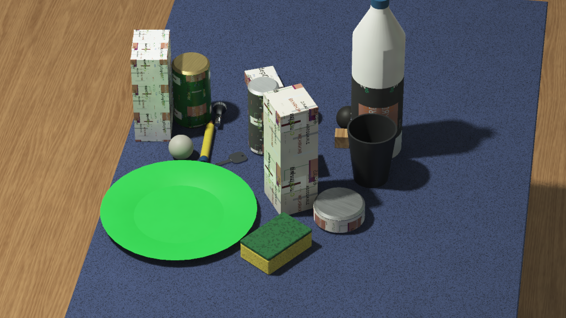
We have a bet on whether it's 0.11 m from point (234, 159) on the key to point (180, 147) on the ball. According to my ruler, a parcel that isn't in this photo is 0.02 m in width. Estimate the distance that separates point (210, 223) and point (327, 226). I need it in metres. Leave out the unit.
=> 0.19
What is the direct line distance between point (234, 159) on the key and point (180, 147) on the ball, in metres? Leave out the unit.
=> 0.1
